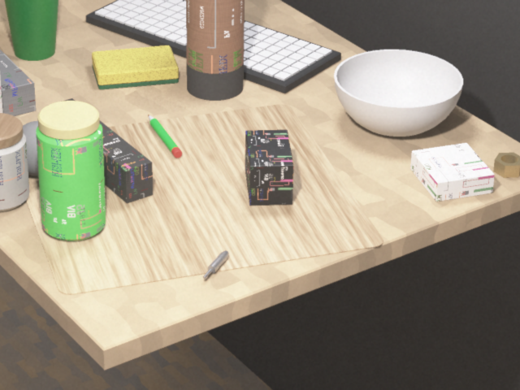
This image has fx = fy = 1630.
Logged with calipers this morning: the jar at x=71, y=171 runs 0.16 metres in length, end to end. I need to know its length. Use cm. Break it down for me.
Actual size = 16.0 cm (your figure)
So the length is 16.0 cm.
